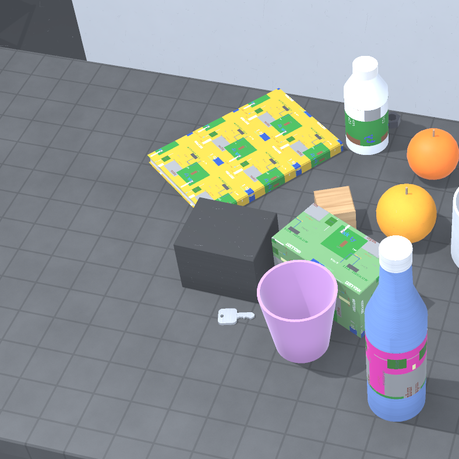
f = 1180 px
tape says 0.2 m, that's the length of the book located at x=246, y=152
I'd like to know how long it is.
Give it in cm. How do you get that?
Actual size ≈ 20.0 cm (as stated)
So the length is 20.0 cm.
